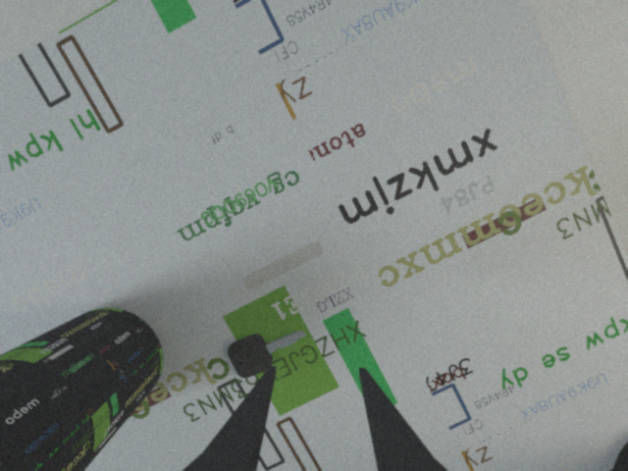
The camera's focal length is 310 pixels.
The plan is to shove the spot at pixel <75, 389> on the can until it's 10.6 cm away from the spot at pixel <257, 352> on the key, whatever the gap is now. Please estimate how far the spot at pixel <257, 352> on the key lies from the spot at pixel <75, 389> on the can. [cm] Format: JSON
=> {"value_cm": 9.4}
